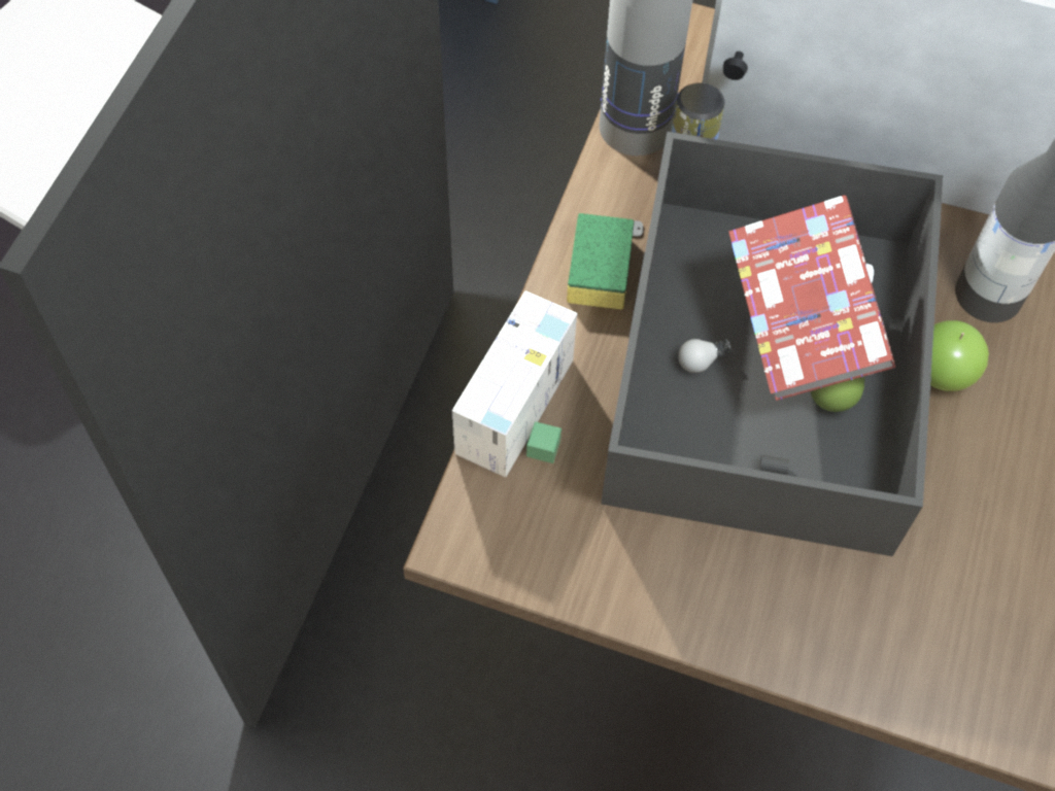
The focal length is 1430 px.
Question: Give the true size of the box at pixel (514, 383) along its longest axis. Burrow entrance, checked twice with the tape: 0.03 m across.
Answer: 0.18 m.

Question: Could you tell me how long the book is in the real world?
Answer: 0.18 m.

